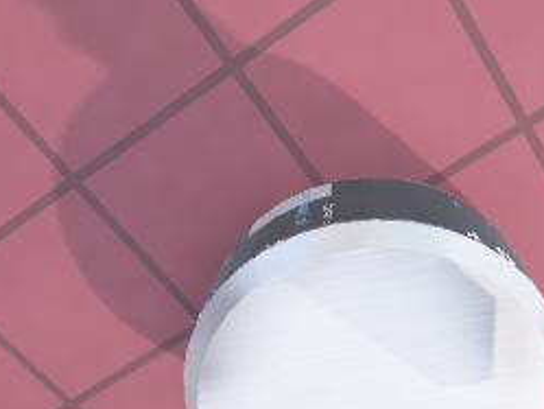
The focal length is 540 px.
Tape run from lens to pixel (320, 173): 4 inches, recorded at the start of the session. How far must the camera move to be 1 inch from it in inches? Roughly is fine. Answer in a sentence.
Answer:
That comes to 3 inches.
